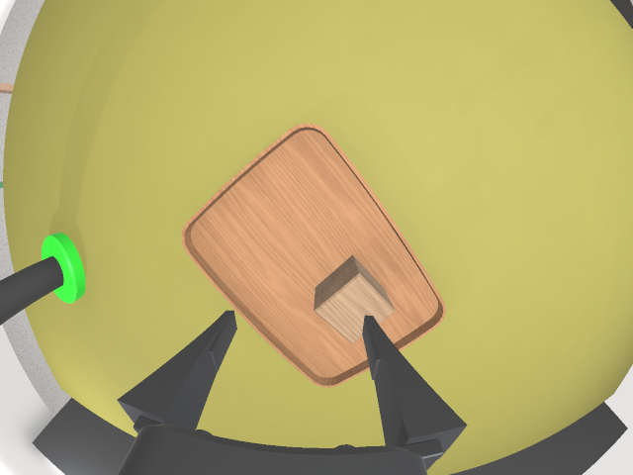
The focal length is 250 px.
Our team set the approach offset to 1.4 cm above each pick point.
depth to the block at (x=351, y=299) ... 15 cm
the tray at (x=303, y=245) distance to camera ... 19 cm
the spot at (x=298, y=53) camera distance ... 15 cm
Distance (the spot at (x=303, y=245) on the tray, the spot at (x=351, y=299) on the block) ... 6 cm
